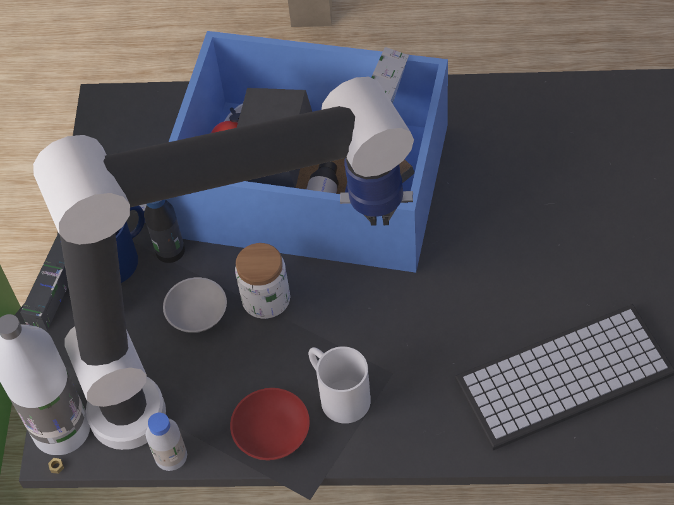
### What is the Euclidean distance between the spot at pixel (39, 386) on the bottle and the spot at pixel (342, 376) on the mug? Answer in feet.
1.5 ft

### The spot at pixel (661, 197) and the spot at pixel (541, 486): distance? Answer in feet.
2.8 ft

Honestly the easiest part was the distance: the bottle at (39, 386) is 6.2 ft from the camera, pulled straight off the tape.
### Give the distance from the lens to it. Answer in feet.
6.2 ft

